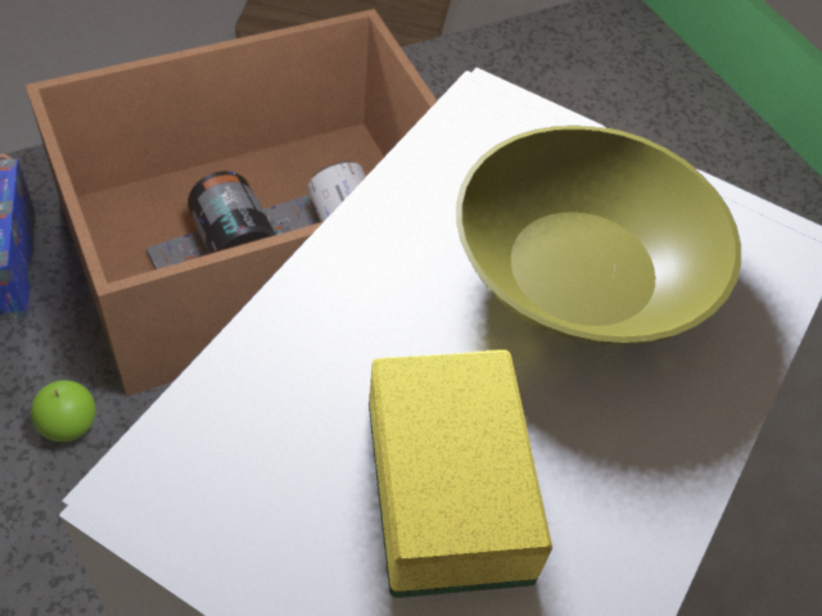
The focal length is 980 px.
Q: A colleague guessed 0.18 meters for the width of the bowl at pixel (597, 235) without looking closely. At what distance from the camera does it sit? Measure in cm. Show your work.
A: Real span ≈ 13.0 cm
Edges: (456, 200), (738, 271)
Span in the image = √((738 − 456)² + (271 − 200)²) = 291 px
Depth = focal length × real span / span in the image = 980 × 13.0 / 291 = 43.8 cm
